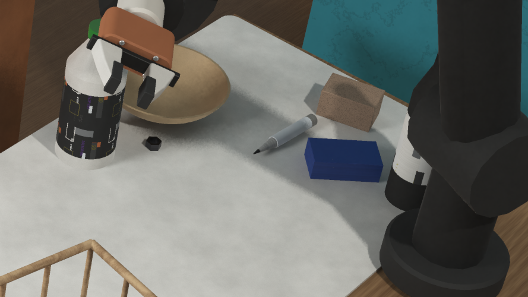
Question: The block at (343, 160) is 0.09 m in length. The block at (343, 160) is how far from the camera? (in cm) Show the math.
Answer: Real size ≈ 9.0 cm (given)
Opposite edges: (305, 157), (382, 162)
Apparent size = √((382 - 305)² + (162 - 157)²) = 77 px
Focal length ≈ 1870 px
Depth = focal length · real size / apparent size = 1870 · 9.0 / 77 = 218.6 cm
